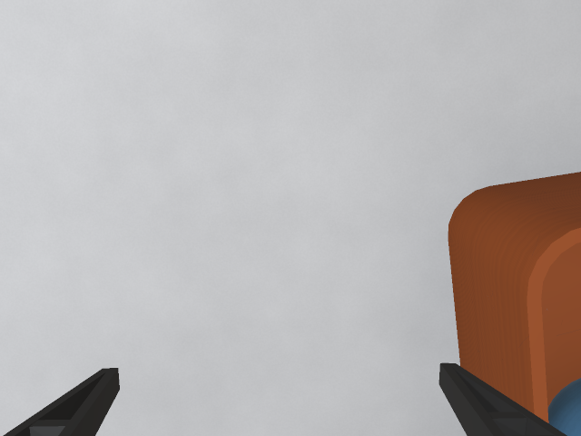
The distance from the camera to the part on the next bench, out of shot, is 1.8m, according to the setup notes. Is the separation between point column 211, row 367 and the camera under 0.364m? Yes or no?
yes
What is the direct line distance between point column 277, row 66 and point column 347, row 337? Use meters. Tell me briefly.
About 0.122m, straight-line.
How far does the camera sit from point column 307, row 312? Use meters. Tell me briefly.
I'd say 0.227m.
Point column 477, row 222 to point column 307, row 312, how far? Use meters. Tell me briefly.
About 0.083m apart.
